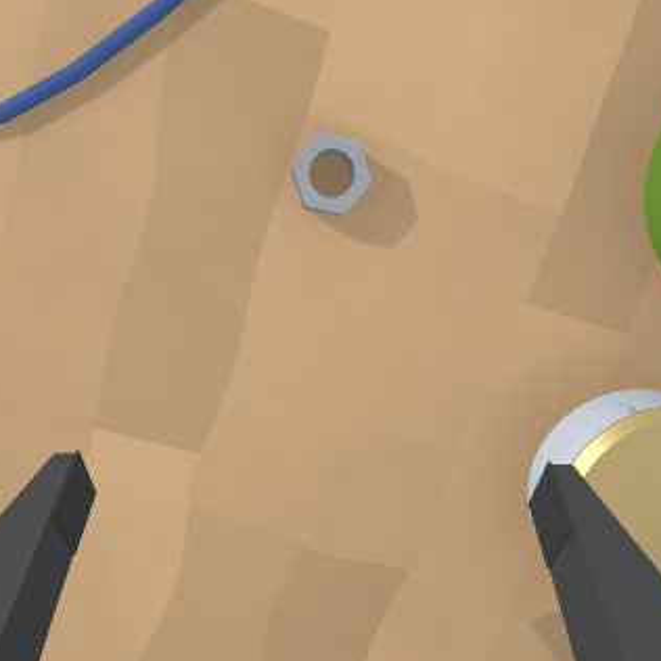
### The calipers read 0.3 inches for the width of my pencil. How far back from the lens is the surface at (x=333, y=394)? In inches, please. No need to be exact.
I'd say 10 inches.

